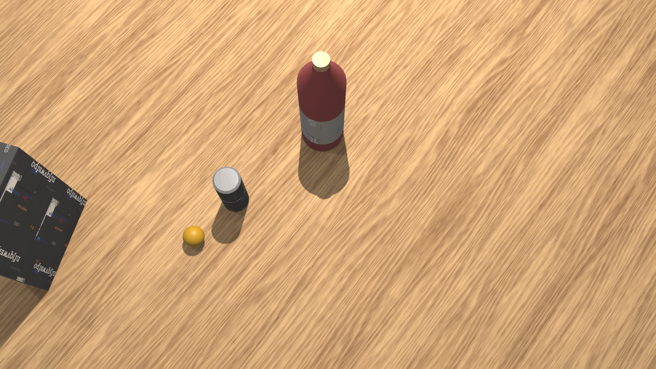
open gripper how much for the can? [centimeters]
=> 5 cm
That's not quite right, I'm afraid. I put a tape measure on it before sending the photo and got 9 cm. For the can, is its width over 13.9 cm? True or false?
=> false
